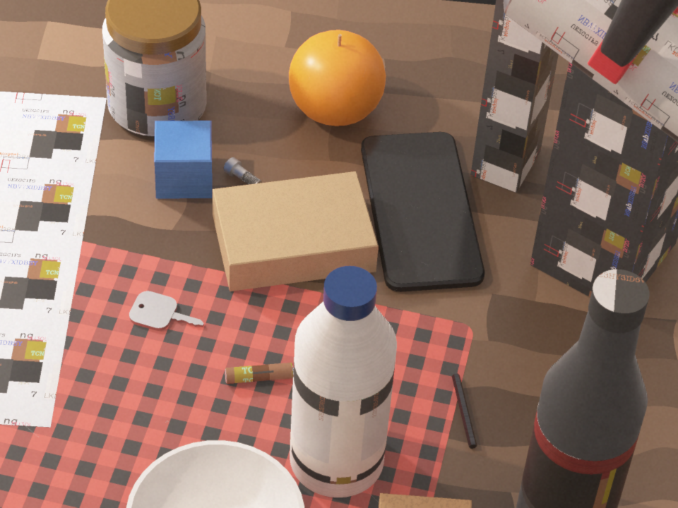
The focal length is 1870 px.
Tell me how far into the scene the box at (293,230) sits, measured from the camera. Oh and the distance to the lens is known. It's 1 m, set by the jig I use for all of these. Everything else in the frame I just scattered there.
1 m
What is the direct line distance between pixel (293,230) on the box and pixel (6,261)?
0.155 m
